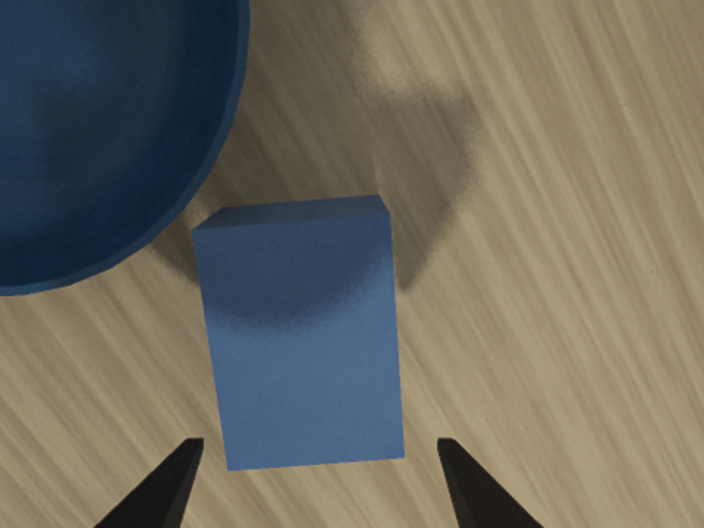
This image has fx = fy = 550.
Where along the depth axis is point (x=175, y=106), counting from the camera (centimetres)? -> 18.4
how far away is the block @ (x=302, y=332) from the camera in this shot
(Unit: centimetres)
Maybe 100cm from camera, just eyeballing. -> 17
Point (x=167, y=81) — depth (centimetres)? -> 18.5
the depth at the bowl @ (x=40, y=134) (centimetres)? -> 19.3
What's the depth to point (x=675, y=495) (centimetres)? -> 24.2
